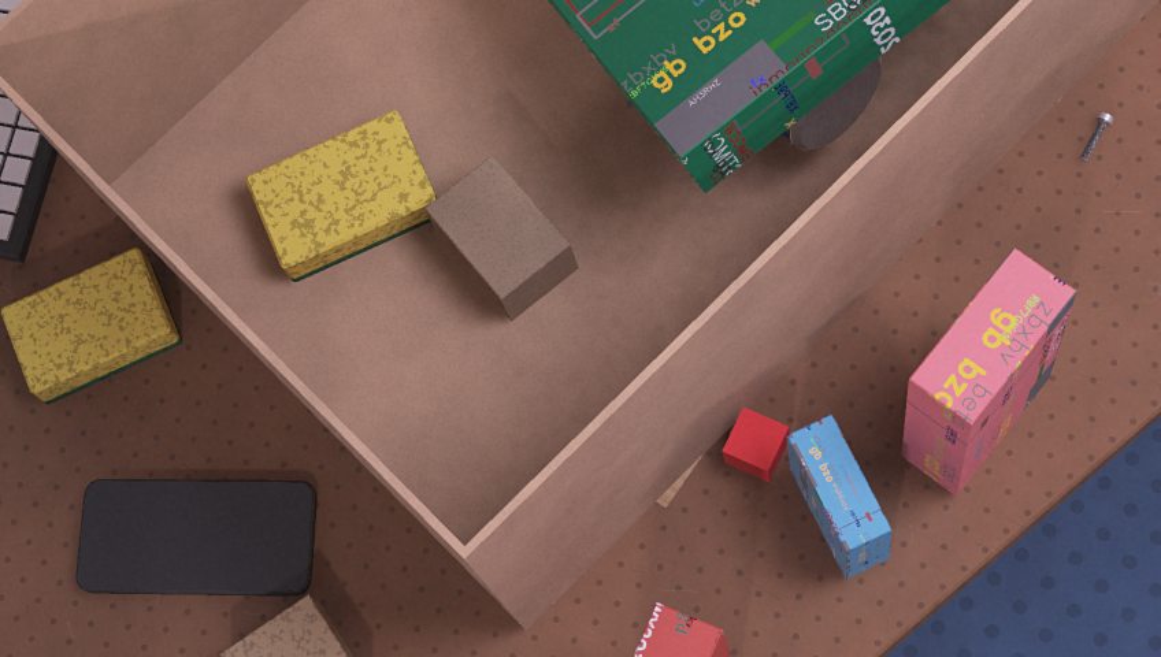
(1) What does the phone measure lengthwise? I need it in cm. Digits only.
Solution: 14.5
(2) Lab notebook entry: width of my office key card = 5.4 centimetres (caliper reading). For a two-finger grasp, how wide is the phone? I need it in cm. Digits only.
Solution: 7
